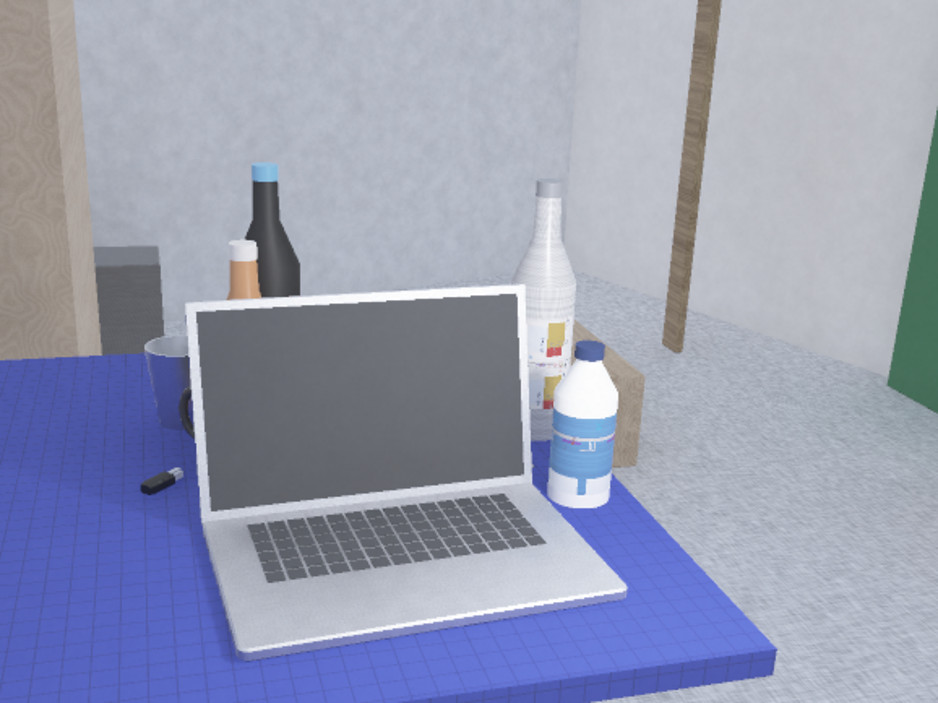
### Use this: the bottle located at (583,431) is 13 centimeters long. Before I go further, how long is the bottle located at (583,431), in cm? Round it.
13 centimeters

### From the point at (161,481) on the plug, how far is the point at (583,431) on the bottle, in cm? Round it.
approximately 32 centimeters

